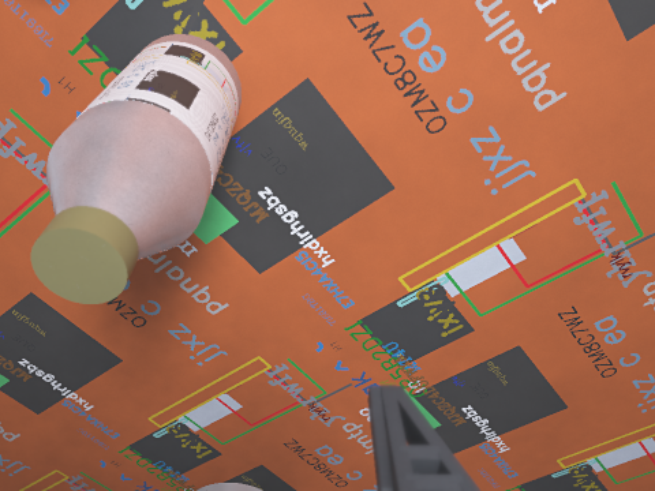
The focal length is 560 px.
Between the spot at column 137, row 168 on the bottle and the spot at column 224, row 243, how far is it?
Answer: 17.7 cm.
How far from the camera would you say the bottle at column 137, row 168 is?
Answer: 19.1 cm.
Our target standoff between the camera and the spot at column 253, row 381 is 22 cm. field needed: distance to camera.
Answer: 44.1 cm.
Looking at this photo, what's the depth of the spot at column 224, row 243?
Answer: 36.6 cm.
